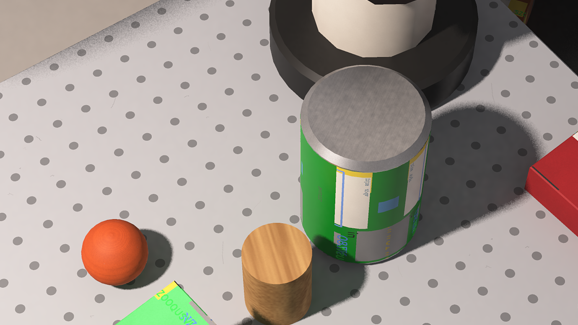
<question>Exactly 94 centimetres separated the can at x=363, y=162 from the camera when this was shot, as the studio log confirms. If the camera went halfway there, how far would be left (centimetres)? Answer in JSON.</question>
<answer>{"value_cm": 47}</answer>
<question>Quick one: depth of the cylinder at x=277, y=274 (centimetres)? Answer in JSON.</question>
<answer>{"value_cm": 97.4}</answer>
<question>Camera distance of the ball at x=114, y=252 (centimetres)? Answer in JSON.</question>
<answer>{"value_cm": 100.8}</answer>
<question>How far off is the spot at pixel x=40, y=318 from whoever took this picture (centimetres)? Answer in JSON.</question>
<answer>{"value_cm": 103.1}</answer>
